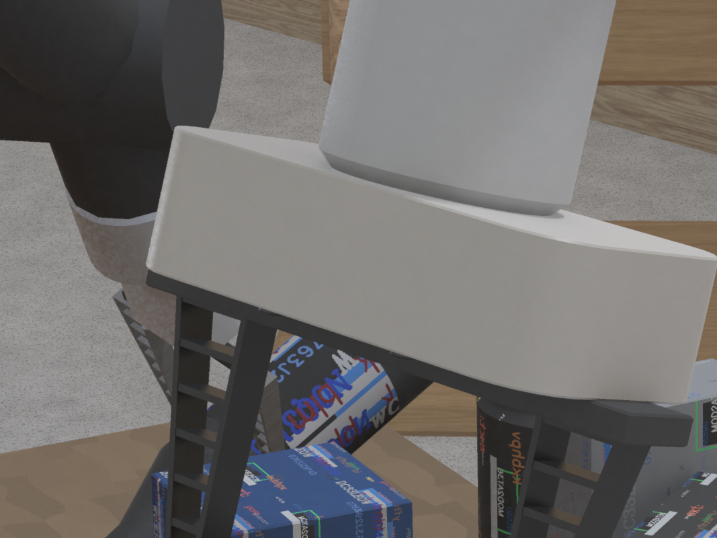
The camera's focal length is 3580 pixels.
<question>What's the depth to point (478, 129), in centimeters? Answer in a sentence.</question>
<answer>Point (478, 129) sits about 66cm away.</answer>
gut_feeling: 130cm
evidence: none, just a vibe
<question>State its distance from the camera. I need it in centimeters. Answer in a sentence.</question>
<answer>Its depth is about 66cm.</answer>
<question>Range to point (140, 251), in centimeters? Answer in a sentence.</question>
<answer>The depth is 151cm.</answer>
